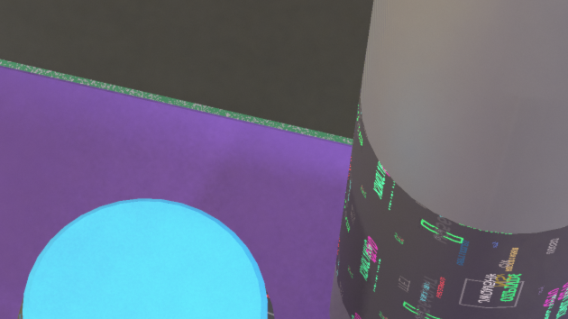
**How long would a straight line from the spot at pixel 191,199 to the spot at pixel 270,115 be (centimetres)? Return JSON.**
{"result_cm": 72.2}

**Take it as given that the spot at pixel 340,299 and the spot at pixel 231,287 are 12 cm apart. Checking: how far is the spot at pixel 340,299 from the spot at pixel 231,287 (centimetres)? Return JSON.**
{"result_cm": 12}

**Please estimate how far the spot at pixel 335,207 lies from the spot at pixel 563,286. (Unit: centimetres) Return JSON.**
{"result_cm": 15.9}

